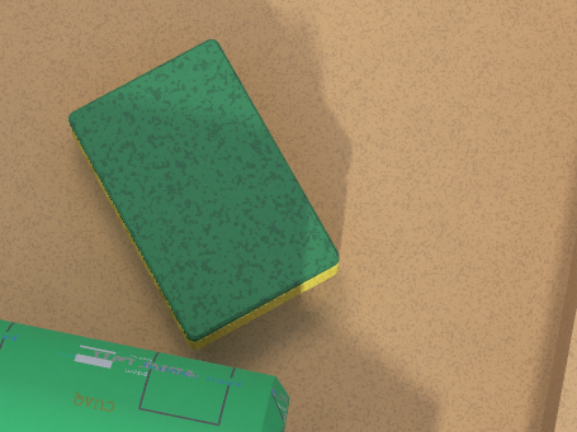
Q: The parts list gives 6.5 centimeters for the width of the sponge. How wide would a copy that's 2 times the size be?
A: 13 centimeters.
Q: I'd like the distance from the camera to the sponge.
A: 107 centimeters.
